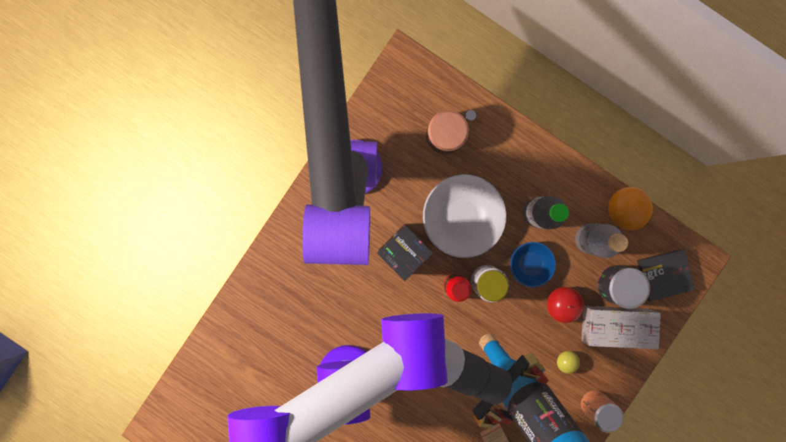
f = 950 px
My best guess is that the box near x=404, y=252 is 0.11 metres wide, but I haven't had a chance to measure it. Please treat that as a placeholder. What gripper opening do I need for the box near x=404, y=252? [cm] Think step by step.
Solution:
Depth ≈ 163.3 cm
Edge pixels: (389, 238), (418, 266)
Apparent size = sqrt((418 - 389)^2 + (266 - 238)^2) = 40 px
Actual size = depth * apparent size / focal length = 163.3 * 40 / 950 = 6.9 cm
